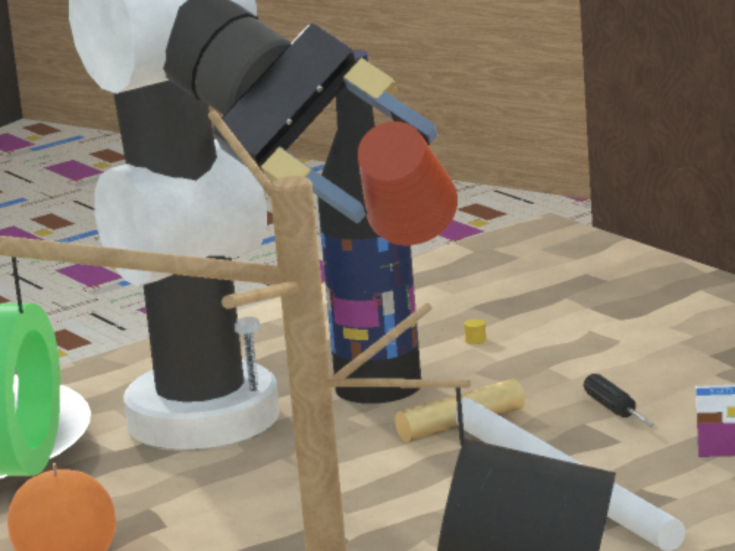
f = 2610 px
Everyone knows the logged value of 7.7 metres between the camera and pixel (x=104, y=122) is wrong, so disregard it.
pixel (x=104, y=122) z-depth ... 6.01 metres
